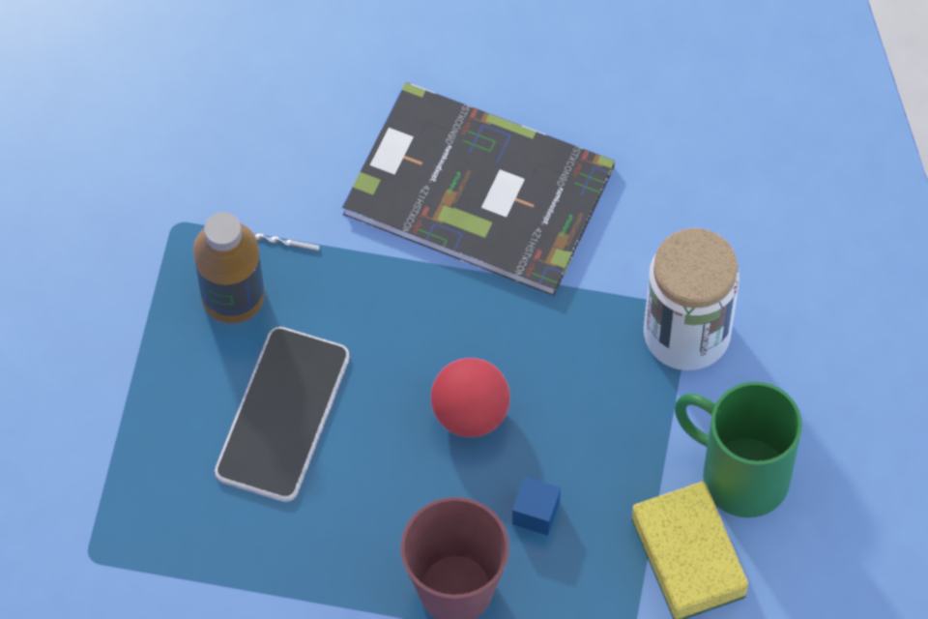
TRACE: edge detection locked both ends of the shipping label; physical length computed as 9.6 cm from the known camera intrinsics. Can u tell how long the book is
20 cm.
